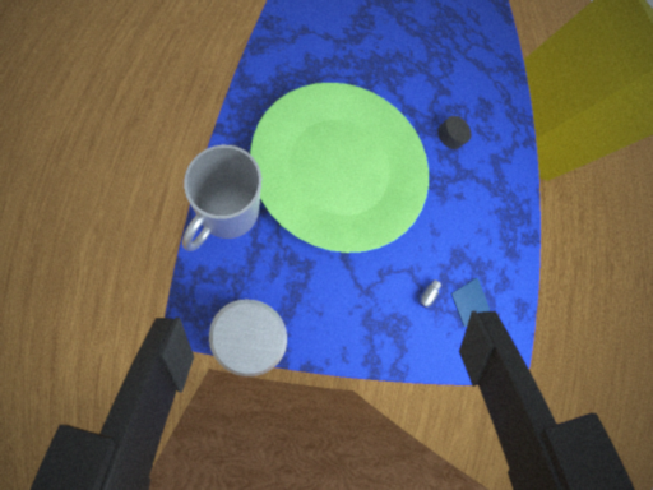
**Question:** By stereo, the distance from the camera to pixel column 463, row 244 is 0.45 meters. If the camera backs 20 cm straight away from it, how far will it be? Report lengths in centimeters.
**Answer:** 65 cm

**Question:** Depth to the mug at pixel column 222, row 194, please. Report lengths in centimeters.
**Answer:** about 38.2 cm

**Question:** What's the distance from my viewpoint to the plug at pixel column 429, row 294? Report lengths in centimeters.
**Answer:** about 40.5 cm

